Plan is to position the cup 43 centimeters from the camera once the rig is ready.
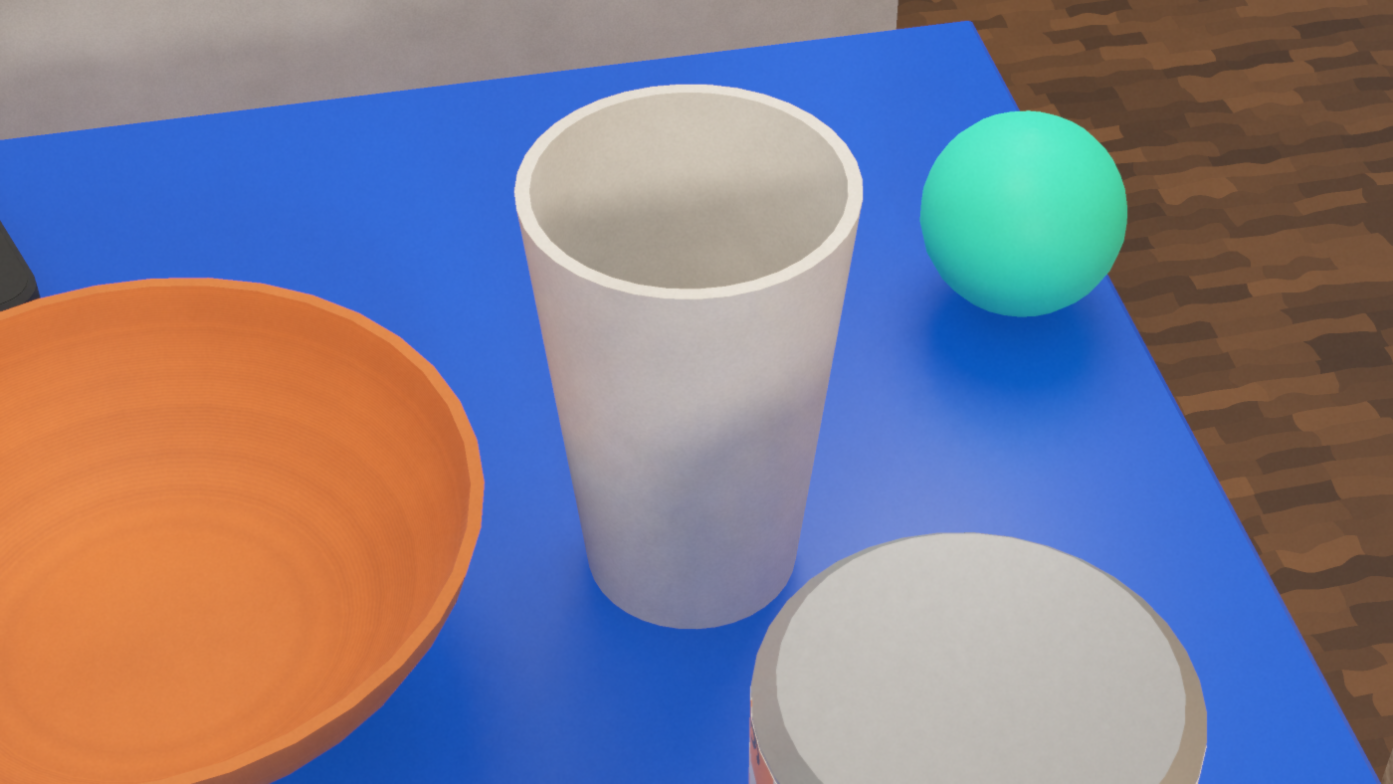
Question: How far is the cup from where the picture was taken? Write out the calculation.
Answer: Physical size ≈ 6.2 cm
Opposite edges: (540, 327), (828, 380)
Size in pixels = sqrt((828 - 540)^2 + (380 - 327)^2) = 293 px
Focal length ≈ 2190 px
Depth = focal length * physical size / size in pixels = 2190 * 6.2 / 293 = 46.3 cm
